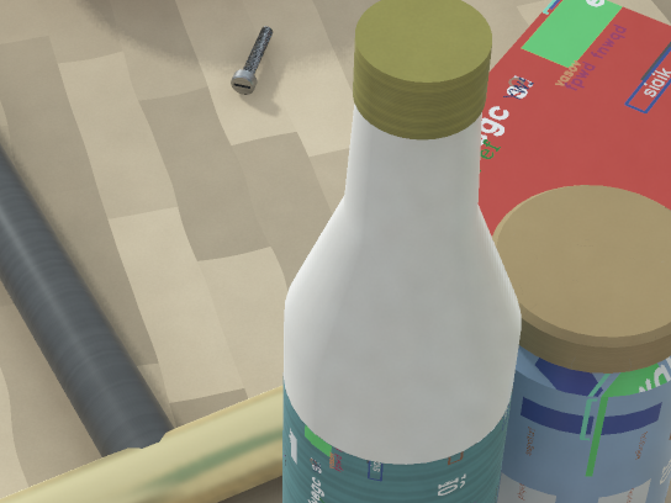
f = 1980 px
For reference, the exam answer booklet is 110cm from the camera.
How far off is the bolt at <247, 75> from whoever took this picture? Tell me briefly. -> Approximately 75.4cm.
